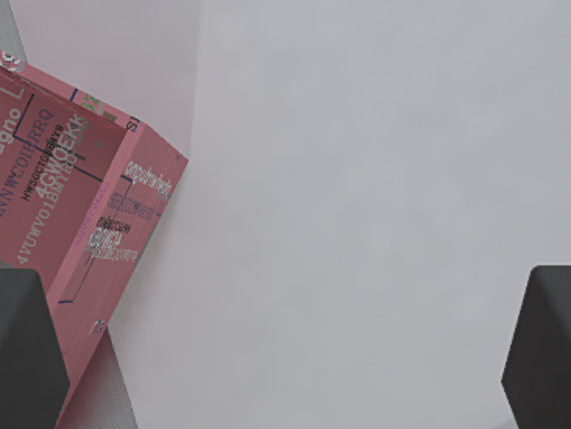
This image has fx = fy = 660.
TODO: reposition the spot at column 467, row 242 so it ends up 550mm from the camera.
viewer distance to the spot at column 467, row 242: 307mm
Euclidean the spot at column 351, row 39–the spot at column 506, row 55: 72mm
